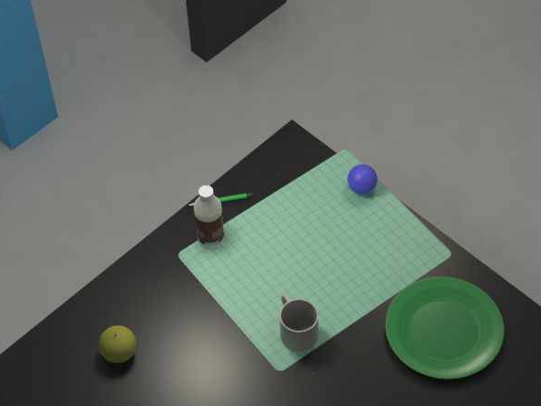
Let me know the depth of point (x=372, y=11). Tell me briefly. Approximately 14.8 feet.
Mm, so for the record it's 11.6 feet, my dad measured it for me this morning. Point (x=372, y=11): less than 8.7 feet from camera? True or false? false
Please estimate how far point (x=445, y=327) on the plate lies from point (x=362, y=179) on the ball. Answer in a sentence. I get 1 foot.
